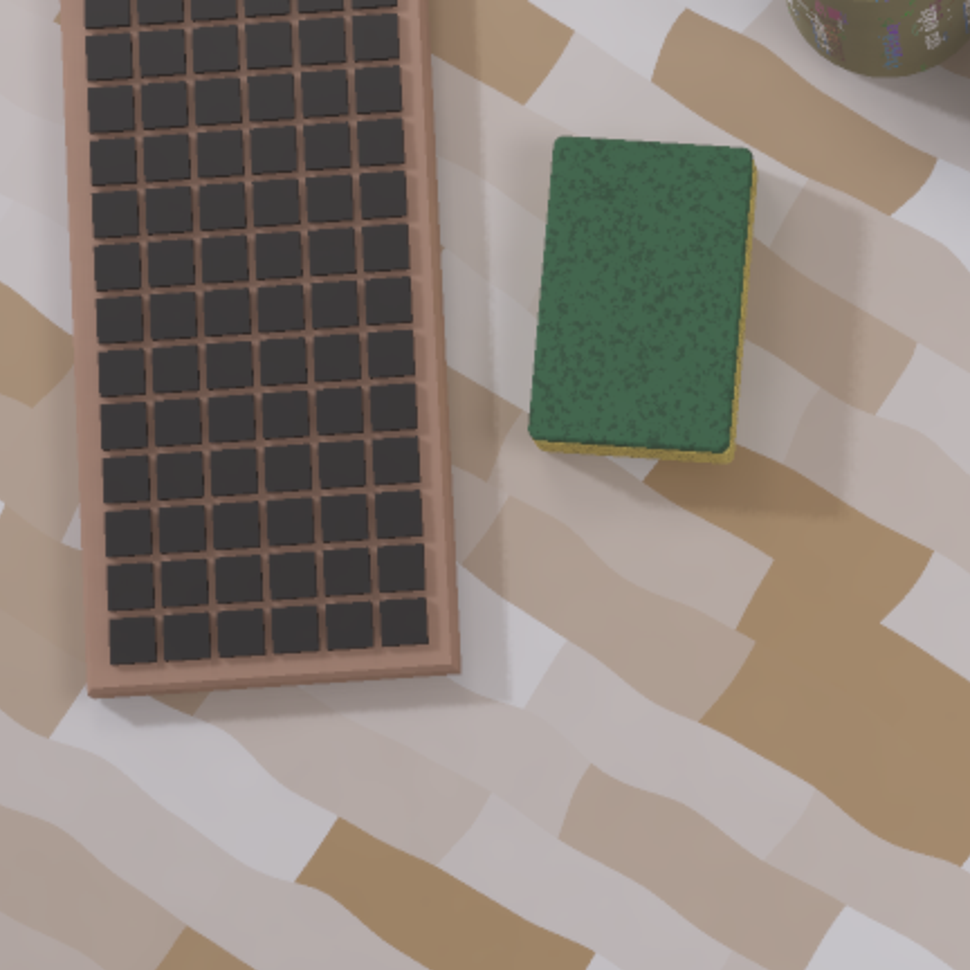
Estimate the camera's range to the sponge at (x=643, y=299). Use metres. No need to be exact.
1.7
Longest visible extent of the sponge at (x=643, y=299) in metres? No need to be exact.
0.1
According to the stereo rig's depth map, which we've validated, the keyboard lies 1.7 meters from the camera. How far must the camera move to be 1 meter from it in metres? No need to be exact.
0.7
